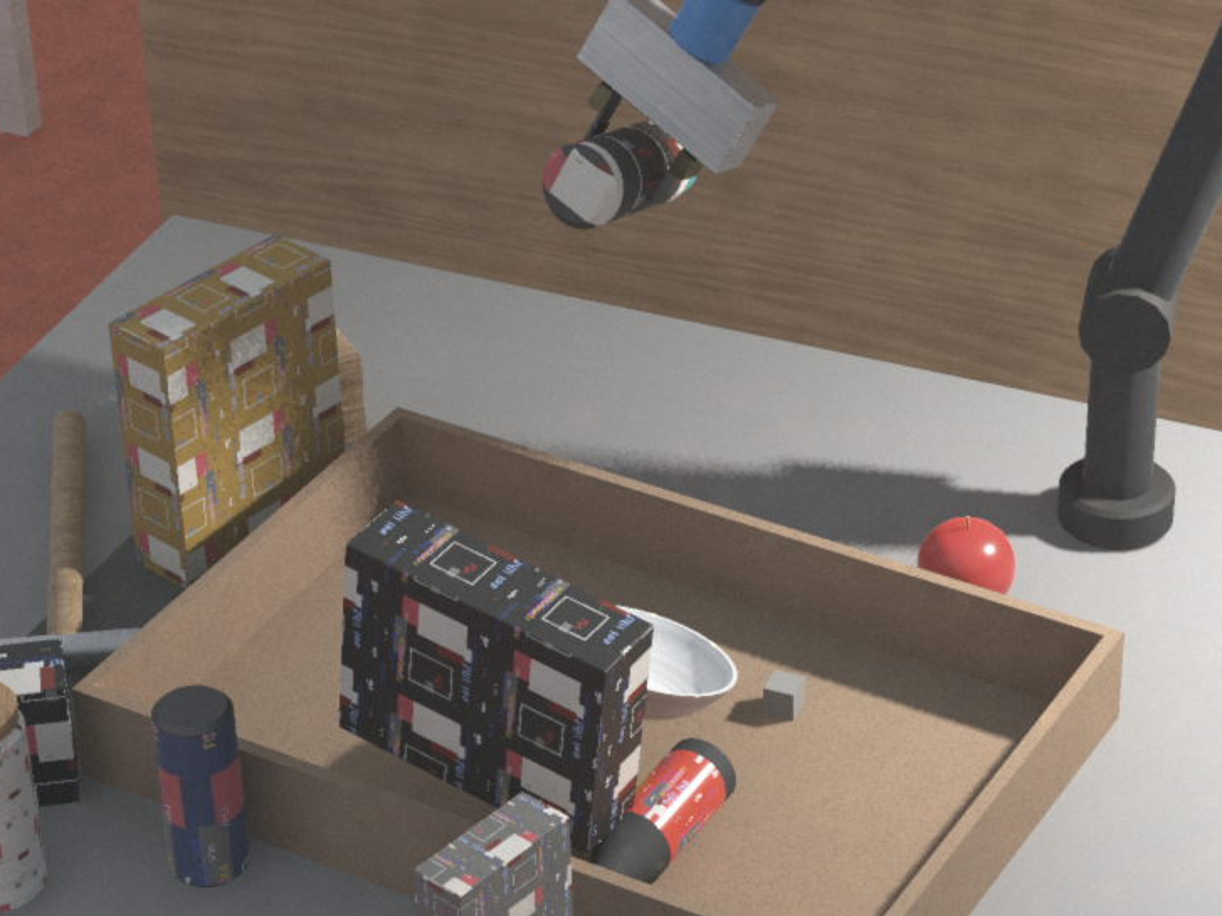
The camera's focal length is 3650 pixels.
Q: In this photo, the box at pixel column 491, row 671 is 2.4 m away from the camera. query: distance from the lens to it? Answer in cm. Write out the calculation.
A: Distance = 240.0 cm (from the question)
There's nothing to calculate: the depth is 240.0 cm.
